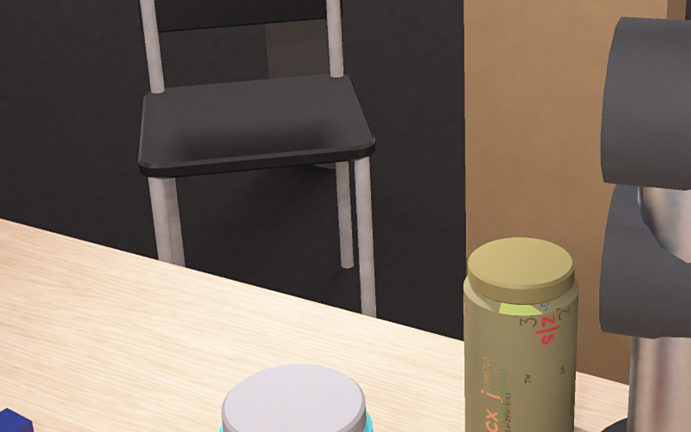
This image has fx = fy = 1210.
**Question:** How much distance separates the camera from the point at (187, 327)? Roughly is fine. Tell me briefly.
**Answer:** About 42 in from the camera.

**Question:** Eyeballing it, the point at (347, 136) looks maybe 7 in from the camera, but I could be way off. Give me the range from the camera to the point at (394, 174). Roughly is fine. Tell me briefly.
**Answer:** It's about 127 in away.

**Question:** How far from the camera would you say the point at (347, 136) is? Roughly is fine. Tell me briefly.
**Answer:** The camera is 89 in from the point at (347, 136).

